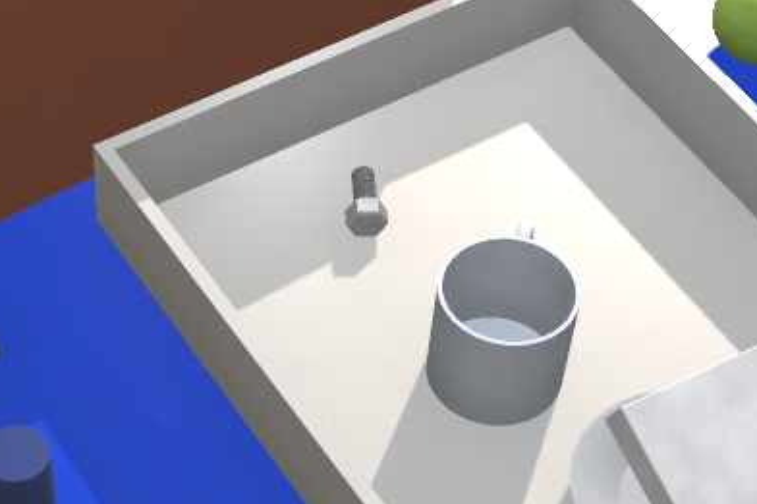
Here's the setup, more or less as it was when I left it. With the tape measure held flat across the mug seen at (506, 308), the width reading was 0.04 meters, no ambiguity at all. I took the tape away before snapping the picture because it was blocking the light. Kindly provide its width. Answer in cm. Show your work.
Real size = 4.0 cm (from the question)
No estimate is needed, so the answer is 4.0 cm.
